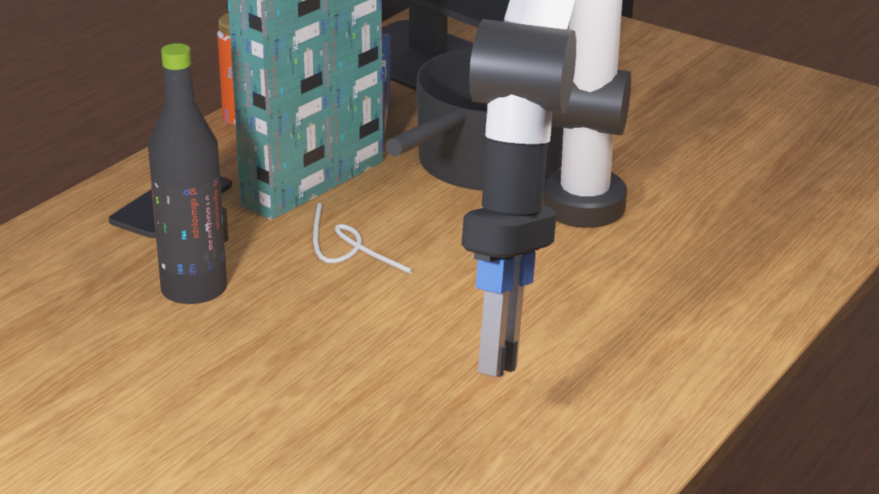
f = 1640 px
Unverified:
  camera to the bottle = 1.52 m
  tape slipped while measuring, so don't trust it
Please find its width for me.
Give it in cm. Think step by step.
Distance from the camera ≈ 180.9 cm
Opposite edges: (150, 176), (219, 171)
Apparent size = √((219 - 150)² + (176 - 171)²) = 69 px
Physical size = distance from the camera · apparent size / focal length = 180.9 · 69 / 1640 = 7.6 cm
